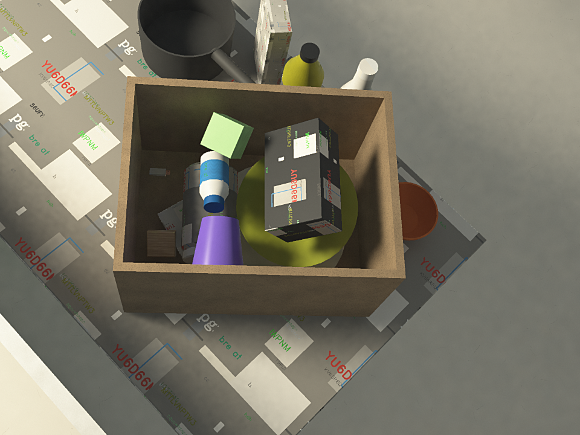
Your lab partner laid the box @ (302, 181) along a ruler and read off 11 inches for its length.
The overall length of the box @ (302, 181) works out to 11 inches.
